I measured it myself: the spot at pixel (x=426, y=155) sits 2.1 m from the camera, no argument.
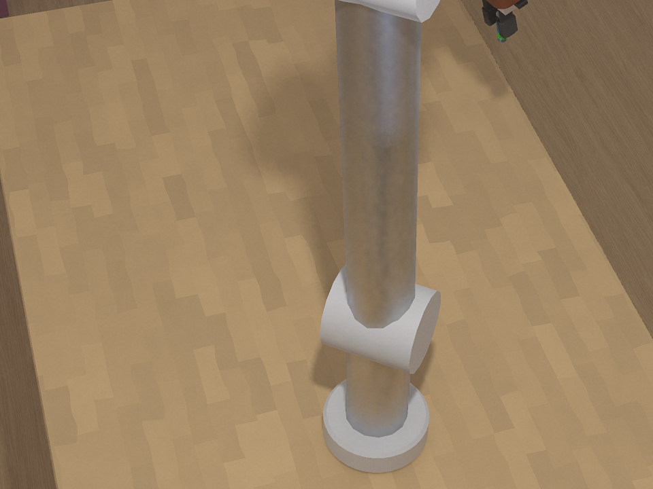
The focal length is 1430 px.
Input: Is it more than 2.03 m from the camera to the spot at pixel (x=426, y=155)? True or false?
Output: true
